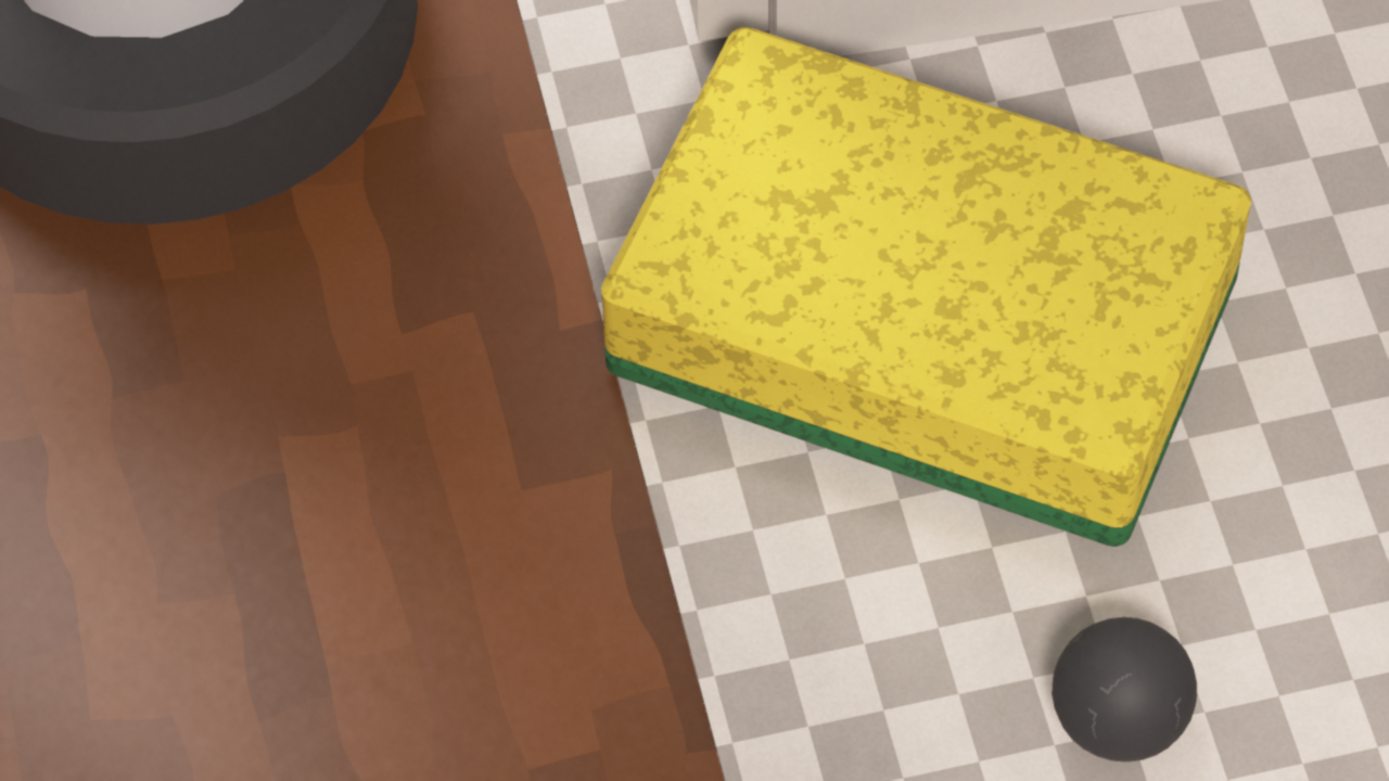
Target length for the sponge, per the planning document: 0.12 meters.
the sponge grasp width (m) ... 0.07
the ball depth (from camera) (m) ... 0.7
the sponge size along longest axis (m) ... 0.11
